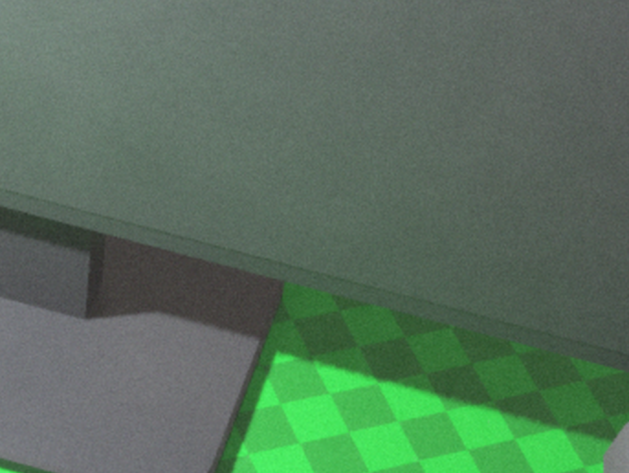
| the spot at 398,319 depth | 1014 mm |
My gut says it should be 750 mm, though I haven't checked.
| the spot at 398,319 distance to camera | 1014 mm |
